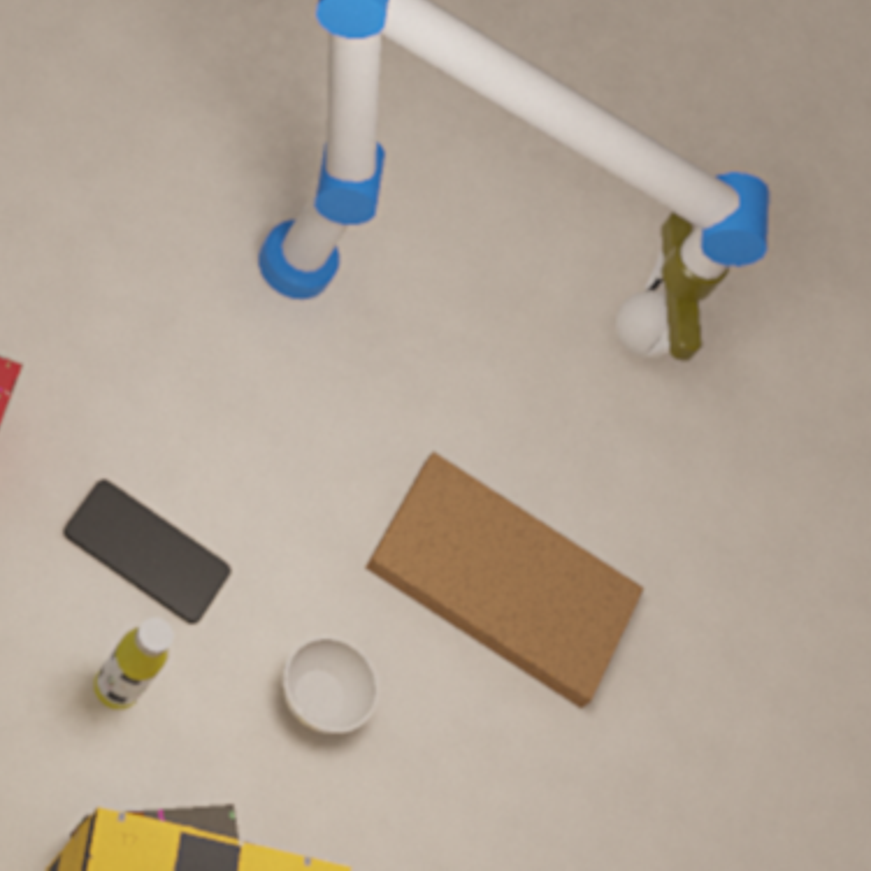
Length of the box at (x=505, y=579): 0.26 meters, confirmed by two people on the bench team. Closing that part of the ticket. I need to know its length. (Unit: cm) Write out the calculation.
Real size ≈ 26.0 cm, as given
There's nothing to calculate: the length is 26.0 cm.
